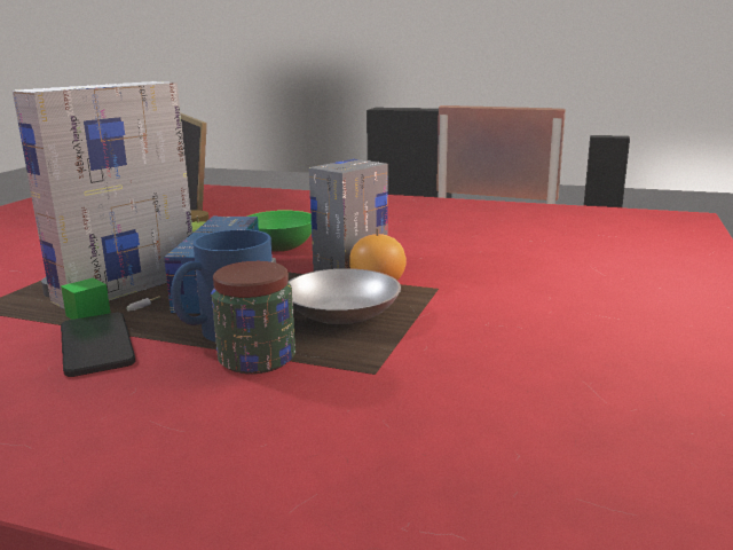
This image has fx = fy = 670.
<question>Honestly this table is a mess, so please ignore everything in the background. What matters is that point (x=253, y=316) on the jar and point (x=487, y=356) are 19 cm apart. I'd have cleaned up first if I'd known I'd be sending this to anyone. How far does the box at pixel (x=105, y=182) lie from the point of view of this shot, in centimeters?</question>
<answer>64.6</answer>
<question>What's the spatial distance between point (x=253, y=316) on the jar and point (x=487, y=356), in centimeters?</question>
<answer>19</answer>
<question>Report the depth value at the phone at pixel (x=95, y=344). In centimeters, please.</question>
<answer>56.4</answer>
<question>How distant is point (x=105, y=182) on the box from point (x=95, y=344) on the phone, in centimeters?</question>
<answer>16.9</answer>
